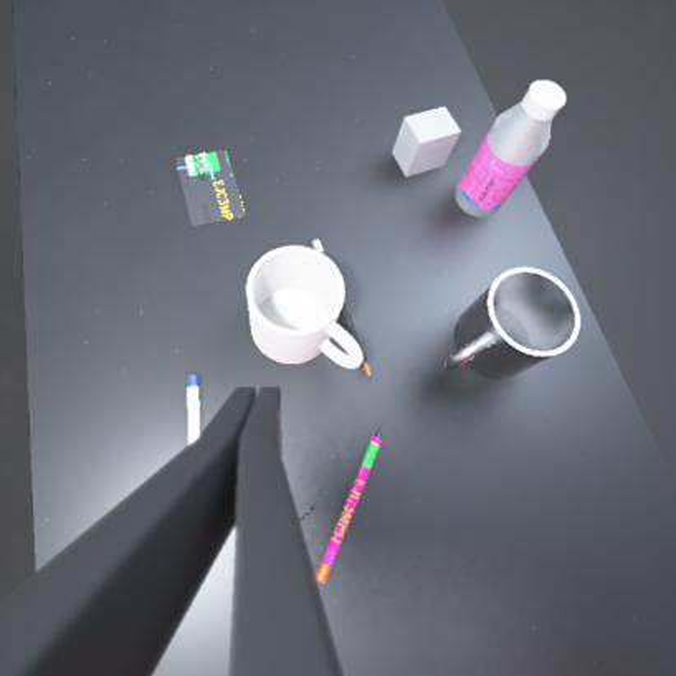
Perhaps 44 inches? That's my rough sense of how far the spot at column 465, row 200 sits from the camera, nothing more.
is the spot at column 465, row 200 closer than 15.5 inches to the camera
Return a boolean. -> false
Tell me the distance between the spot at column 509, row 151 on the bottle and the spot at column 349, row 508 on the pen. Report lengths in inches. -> 13.3
